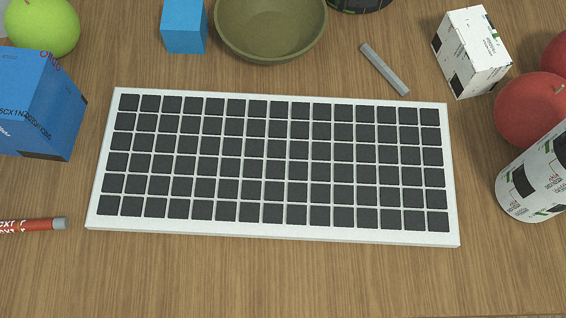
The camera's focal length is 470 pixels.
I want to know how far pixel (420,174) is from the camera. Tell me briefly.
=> About 39.3 centimeters from the camera.
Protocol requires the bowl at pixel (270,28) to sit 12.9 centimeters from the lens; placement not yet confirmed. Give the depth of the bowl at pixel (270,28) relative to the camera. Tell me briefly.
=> 46.4 centimeters or so.
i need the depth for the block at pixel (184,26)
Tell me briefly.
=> 42.5 centimeters, roughly.
